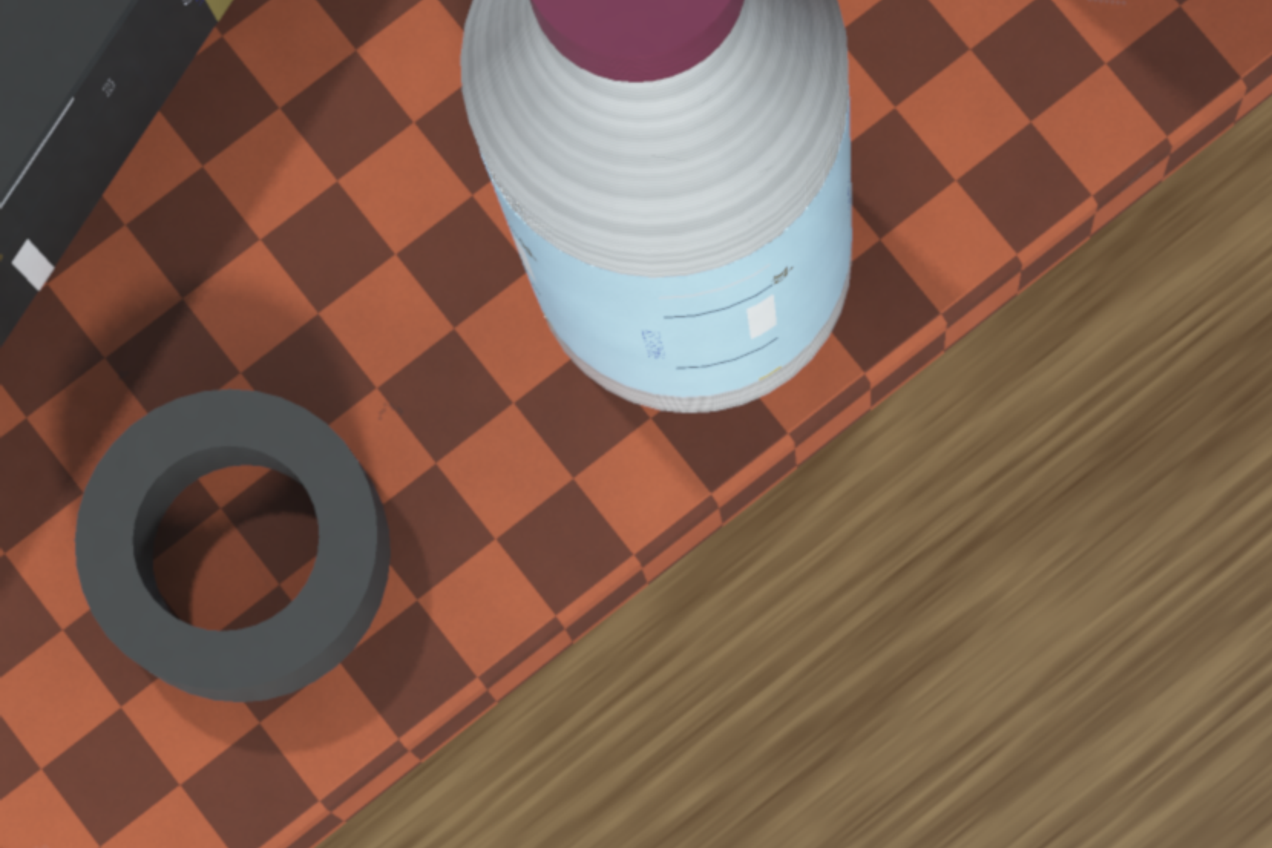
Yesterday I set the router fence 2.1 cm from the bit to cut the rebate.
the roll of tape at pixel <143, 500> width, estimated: 5.4 cm
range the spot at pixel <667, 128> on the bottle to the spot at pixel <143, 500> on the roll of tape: 16.6 cm
